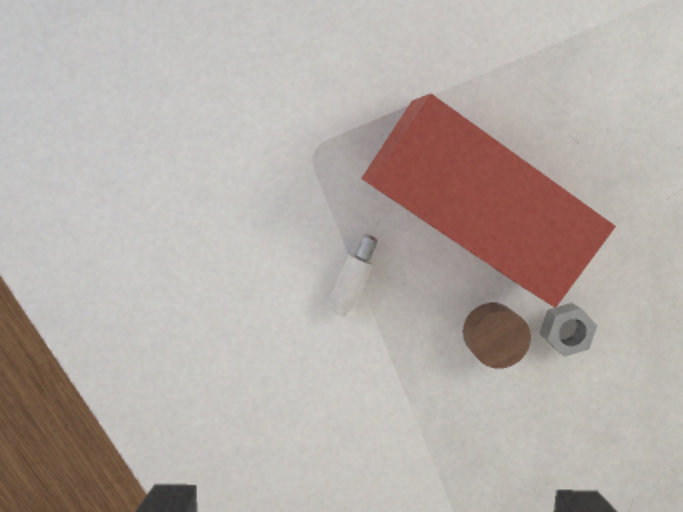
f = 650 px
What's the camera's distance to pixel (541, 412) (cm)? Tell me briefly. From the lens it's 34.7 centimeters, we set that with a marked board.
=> Depth: 34.7 cm.
